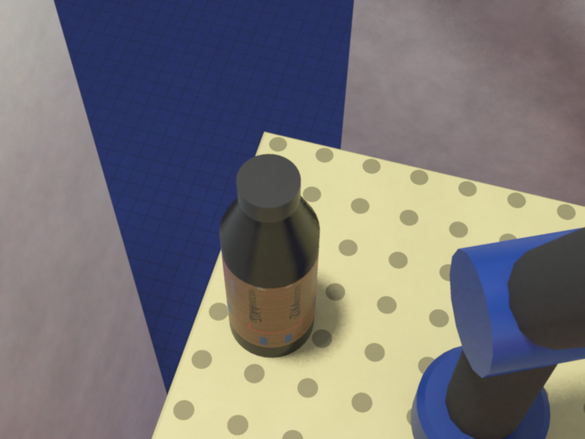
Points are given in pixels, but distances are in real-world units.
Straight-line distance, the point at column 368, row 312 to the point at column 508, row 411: 13.2 centimetres.
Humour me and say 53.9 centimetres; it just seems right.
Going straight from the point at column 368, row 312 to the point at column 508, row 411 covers 13.2 centimetres.
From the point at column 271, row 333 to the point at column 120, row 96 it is 135.6 centimetres.
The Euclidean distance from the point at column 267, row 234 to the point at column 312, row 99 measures 138 centimetres.
